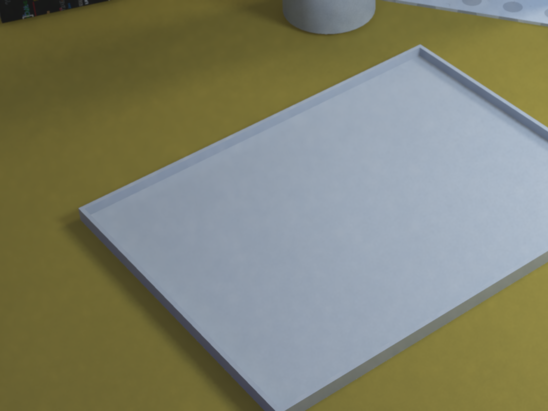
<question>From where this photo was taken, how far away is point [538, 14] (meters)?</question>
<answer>Around 1.029 metres</answer>
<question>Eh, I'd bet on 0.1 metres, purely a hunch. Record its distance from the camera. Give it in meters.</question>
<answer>Around 1.029 metres</answer>
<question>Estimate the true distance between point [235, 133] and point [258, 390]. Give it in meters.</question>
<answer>Around 0.241 metres</answer>
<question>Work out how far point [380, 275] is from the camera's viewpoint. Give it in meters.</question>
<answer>Around 0.812 metres</answer>
